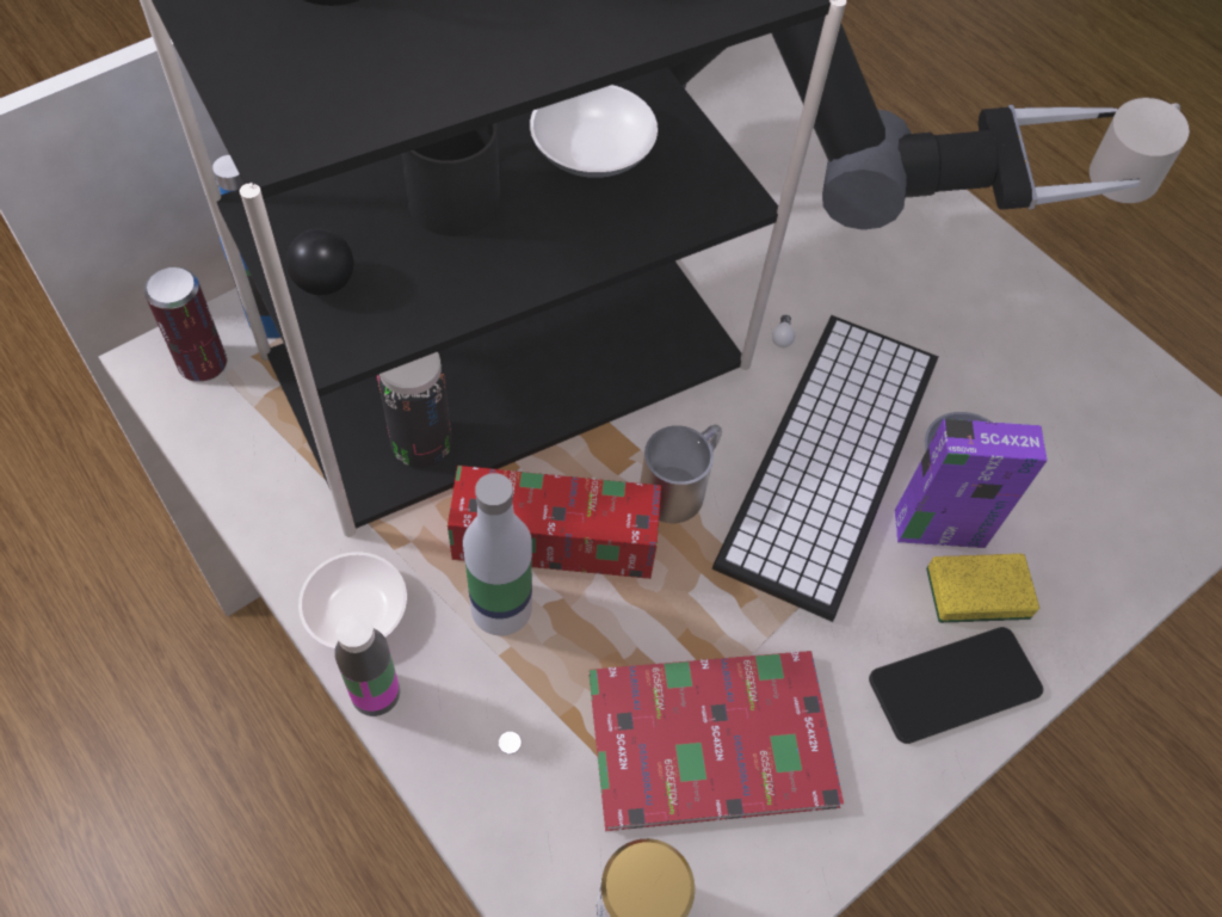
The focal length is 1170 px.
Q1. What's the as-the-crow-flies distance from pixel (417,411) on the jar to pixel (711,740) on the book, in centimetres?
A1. 41.4

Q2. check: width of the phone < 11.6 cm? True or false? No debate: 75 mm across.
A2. true

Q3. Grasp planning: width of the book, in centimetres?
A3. 14.7

